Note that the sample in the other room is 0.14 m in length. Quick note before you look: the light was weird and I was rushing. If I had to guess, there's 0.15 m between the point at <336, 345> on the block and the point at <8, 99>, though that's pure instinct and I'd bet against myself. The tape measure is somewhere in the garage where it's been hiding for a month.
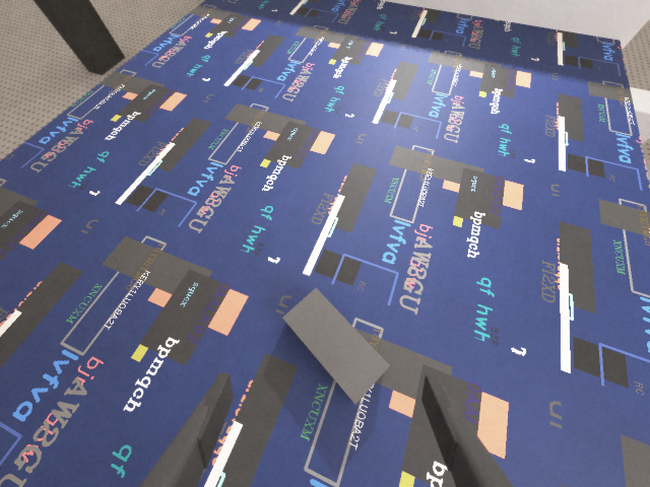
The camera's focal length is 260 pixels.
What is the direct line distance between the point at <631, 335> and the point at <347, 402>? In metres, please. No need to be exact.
0.22 m.
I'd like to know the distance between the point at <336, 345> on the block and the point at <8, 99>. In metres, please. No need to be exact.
2.87 m.
